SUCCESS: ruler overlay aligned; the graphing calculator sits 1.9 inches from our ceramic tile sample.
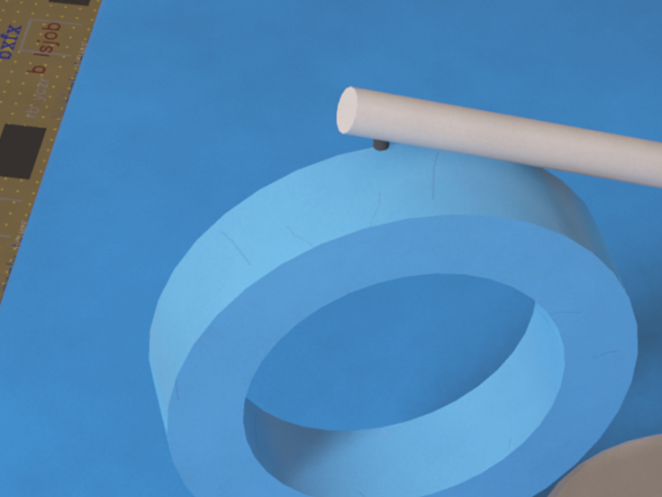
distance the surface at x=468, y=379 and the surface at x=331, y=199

The distance is about 8.6 inches.

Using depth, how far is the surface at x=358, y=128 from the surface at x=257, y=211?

About 1.2 inches.

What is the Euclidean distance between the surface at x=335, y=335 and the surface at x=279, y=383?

My estimate is 1 inch.

